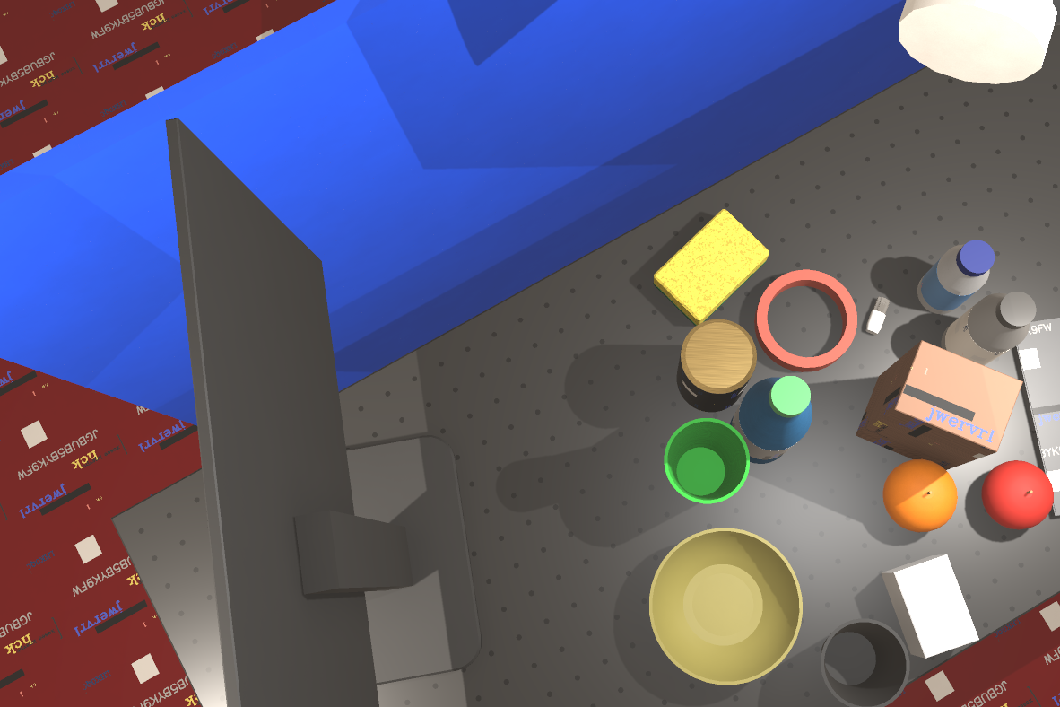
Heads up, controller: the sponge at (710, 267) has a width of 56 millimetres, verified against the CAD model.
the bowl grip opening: 118 millimetres
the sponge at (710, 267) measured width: 56 millimetres
